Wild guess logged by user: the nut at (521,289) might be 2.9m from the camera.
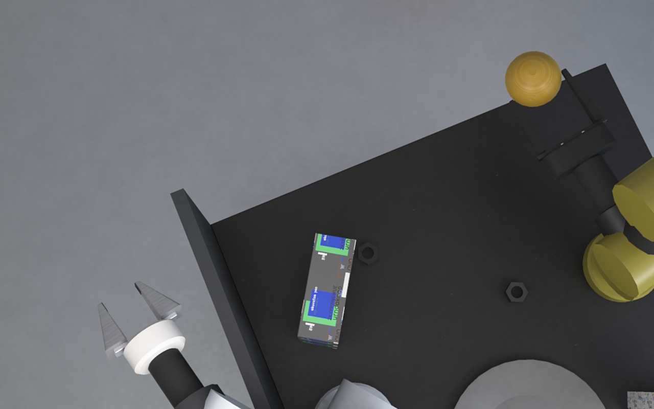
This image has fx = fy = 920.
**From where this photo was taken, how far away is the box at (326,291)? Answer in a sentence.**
The depth of the box at (326,291) is 1.31m.

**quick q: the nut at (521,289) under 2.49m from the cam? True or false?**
true

